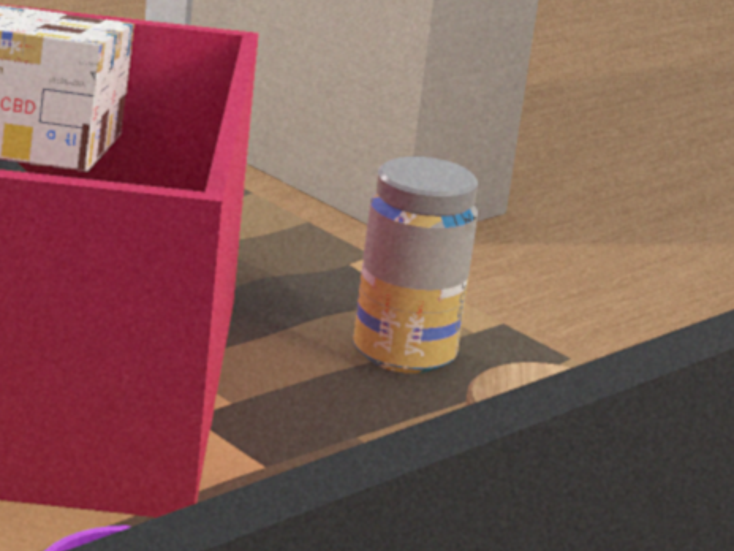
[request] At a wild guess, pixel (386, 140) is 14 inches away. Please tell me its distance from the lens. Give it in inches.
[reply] Somewhere near 118.3 inches.
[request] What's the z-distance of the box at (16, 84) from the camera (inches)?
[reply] 39 inches from the camera.
